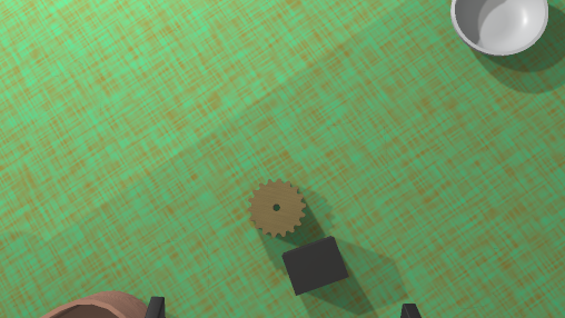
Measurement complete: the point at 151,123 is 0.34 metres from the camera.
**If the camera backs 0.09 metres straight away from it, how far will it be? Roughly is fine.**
That would be 0.43 metres.

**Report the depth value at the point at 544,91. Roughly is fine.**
0.33 metres from the camera.

